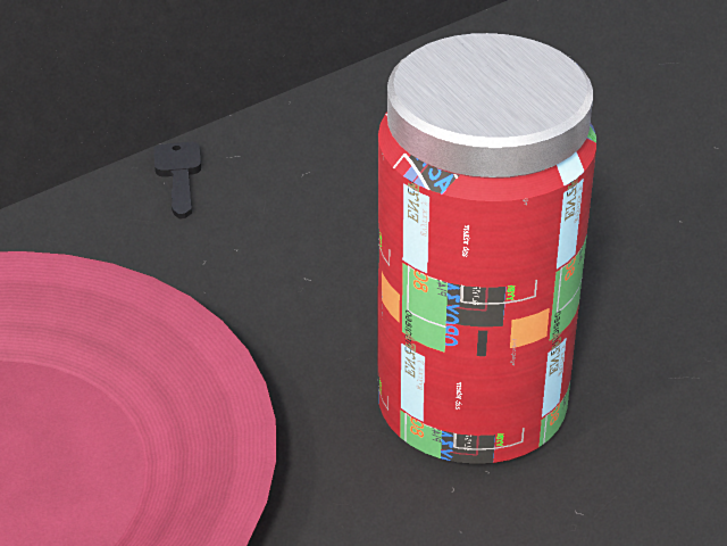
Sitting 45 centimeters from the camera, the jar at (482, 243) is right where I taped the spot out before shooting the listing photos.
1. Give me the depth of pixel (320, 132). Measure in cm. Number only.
67.1
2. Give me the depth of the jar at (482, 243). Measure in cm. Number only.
45
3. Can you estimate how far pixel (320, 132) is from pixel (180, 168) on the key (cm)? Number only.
6.7
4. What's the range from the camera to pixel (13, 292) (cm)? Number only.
56.7
